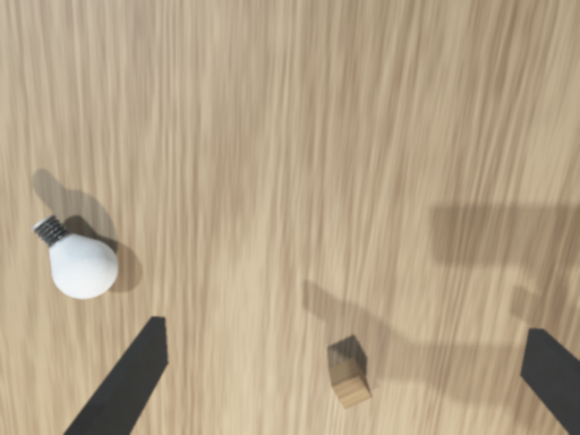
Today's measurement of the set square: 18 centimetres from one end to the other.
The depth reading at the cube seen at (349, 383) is 23.2 centimetres.
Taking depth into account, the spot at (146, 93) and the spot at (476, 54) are 16.8 centimetres apart.
